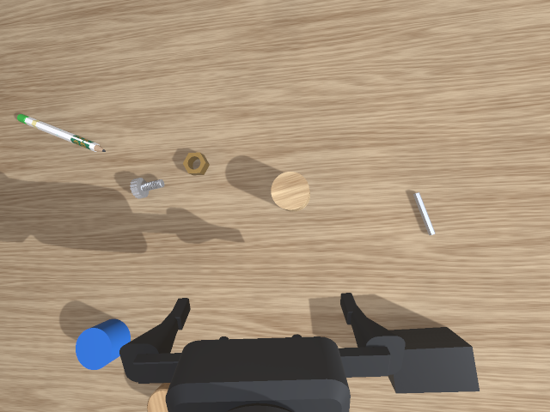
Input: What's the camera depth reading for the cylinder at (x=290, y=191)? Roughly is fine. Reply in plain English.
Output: The distance between the lens and the cylinder at (x=290, y=191) is 22 cm.
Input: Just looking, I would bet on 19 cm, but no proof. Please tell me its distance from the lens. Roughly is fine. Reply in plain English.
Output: Seen from the camera, the cylinder at (x=290, y=191) lies at a depth of 22 cm.
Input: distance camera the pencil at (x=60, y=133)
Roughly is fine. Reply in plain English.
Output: The range from the camera to the pencil at (x=60, y=133) is 29 cm.
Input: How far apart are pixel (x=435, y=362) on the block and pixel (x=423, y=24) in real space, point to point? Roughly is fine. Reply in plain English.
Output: The segment joining pixel (x=435, y=362) on the block and pixel (x=423, y=24) has a length of 27 cm.
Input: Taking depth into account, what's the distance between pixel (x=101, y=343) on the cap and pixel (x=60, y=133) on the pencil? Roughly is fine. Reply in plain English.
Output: Going straight from pixel (x=101, y=343) on the cap to pixel (x=60, y=133) on the pencil covers 21 cm.
